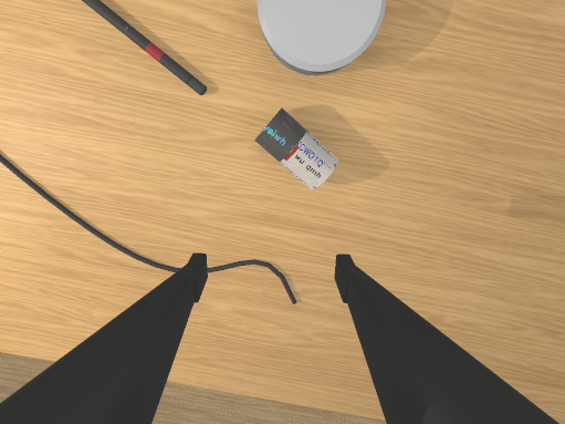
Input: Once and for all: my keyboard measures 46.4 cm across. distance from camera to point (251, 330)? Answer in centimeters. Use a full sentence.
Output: The range from the camera to point (251, 330) is 31.5 cm.
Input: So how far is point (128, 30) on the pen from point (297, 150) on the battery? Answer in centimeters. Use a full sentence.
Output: The distance from point (128, 30) on the pen to point (297, 150) on the battery is 15.6 cm.
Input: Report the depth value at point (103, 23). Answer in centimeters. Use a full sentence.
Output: The range from the camera to point (103, 23) is 22 cm.
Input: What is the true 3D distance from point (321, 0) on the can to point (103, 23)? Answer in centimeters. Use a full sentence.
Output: The distance from point (321, 0) on the can to point (103, 23) is 16.8 cm.
